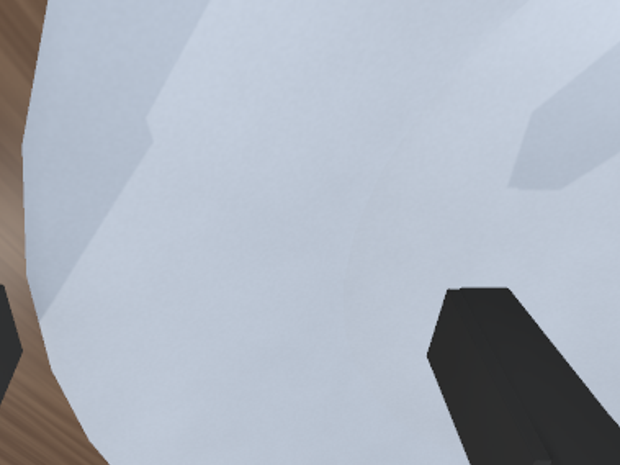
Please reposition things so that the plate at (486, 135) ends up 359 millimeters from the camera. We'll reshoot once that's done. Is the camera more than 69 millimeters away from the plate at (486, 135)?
Yep
